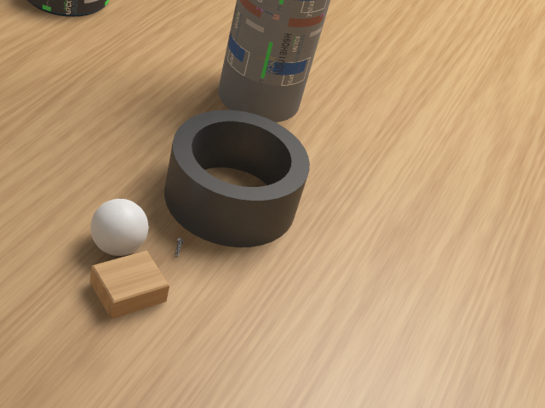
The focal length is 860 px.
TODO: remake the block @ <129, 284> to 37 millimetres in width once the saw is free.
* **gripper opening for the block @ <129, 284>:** 45 millimetres.
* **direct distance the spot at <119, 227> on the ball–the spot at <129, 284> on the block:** 41 millimetres.
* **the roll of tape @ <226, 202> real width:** 99 millimetres.
